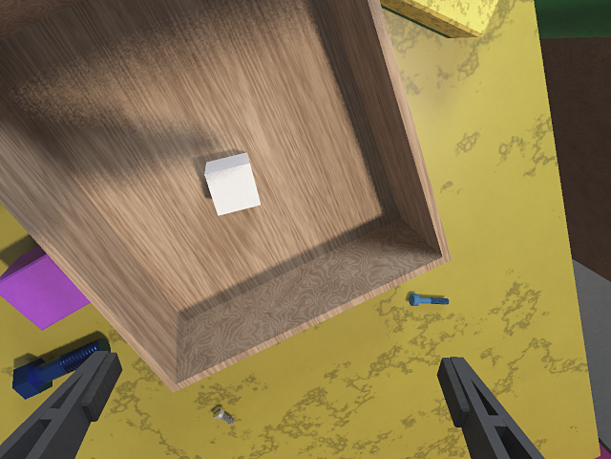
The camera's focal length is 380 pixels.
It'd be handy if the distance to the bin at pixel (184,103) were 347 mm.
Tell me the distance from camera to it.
252 mm.
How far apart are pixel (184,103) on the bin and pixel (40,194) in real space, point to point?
101 mm.
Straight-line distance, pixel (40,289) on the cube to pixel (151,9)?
186 mm.
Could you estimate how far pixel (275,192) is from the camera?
290 mm.
